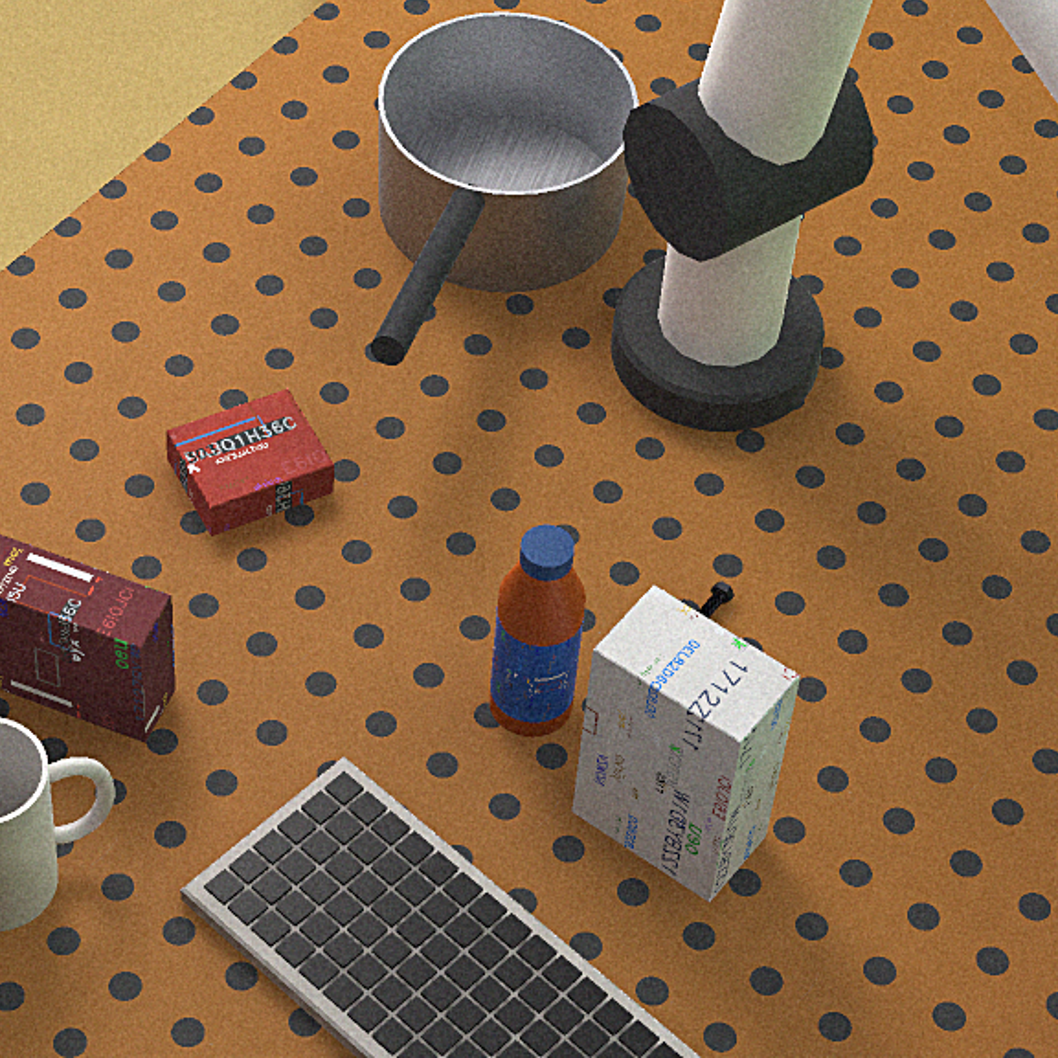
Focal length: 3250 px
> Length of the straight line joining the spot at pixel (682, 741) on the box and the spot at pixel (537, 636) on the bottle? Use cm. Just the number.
12
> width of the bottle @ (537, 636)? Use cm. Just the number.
5
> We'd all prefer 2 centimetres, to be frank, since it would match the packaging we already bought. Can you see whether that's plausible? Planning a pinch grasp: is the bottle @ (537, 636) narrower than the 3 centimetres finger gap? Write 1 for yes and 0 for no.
0
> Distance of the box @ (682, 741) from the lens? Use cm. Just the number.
176
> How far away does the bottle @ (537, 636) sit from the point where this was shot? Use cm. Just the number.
184
